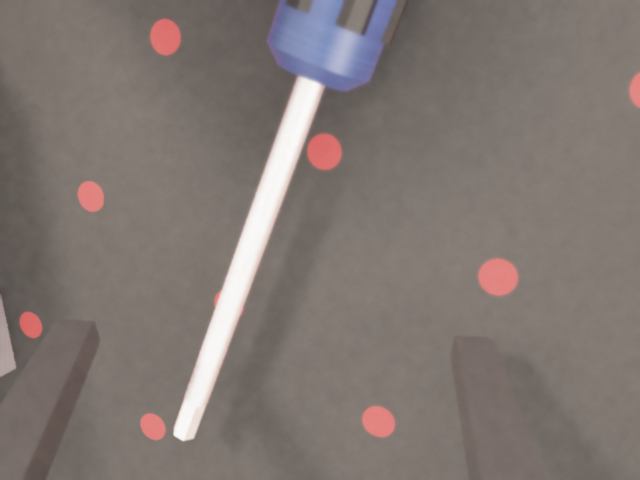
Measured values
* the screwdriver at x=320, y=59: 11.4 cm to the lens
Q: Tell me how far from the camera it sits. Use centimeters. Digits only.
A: 11.4
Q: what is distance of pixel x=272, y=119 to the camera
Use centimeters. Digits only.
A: 14.3
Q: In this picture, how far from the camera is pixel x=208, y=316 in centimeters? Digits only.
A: 16.2
